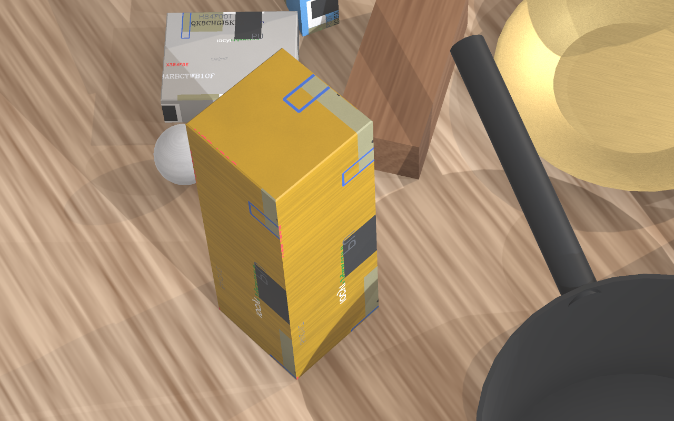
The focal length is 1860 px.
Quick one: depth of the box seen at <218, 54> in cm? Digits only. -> 124
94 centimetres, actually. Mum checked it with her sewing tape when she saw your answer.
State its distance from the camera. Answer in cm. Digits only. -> 94
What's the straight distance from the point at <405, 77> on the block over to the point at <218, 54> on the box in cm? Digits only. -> 10
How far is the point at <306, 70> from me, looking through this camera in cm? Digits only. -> 76
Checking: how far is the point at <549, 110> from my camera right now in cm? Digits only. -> 93
